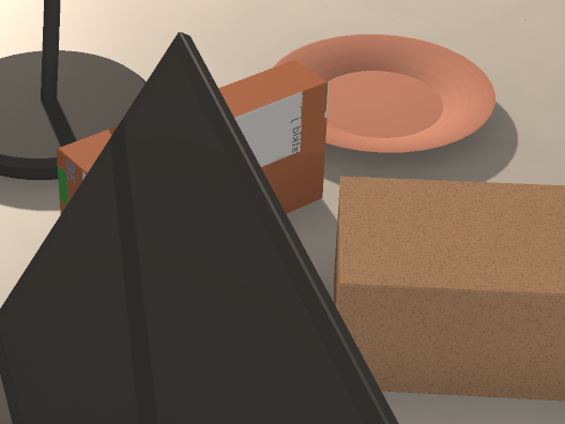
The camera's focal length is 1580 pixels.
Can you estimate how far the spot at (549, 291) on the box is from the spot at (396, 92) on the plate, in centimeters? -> ~34 centimeters
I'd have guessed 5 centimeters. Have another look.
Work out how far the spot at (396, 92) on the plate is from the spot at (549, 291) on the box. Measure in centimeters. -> ~34 centimeters
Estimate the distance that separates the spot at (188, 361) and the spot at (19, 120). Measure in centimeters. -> ~42 centimeters
